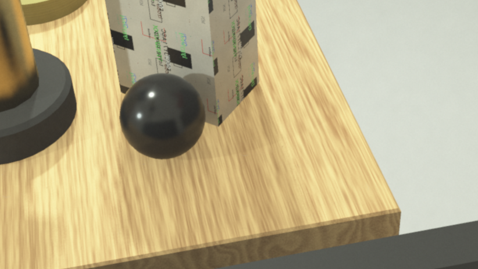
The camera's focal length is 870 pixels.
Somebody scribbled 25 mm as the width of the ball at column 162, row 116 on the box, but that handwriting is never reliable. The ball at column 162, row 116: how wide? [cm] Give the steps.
Depth ≈ 66.0 cm
Endpoints: (132, 85), (192, 146)
Span in the image = √((192 - 132)² + (146 - 85)²) = 86 px
True span = depth × span in the image / focal length = 66.0 × 86 / 870 = 6.5 cm
